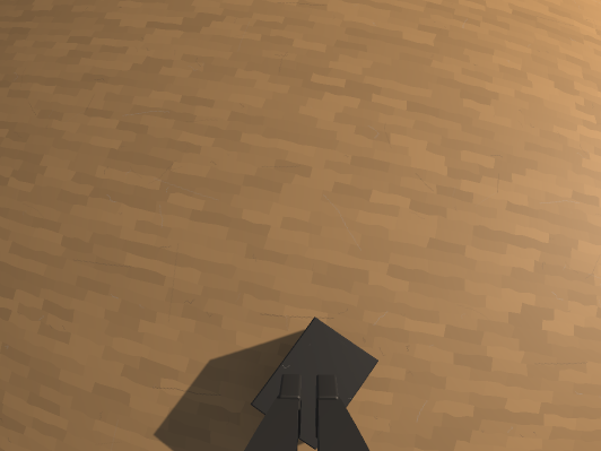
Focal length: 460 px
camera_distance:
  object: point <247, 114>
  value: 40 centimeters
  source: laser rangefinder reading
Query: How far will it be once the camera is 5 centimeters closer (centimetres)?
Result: 35 centimeters.
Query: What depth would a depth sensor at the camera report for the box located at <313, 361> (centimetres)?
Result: 28 centimeters.
